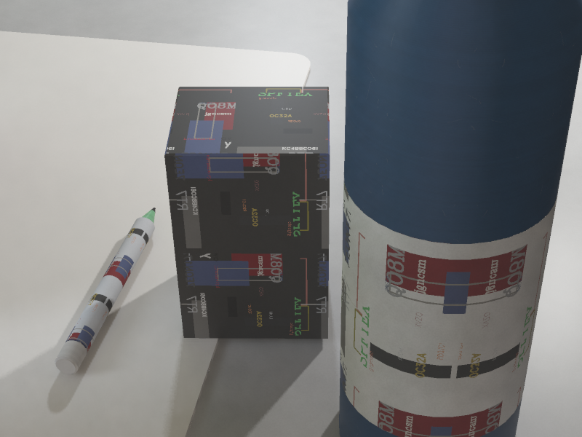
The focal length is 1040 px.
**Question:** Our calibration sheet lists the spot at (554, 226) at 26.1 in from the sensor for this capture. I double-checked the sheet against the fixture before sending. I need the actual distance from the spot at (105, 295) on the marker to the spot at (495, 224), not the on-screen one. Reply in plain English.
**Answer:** It comes to 10.7 in.

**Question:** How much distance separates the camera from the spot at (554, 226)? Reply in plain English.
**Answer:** I'll go with the given 26.1 in.

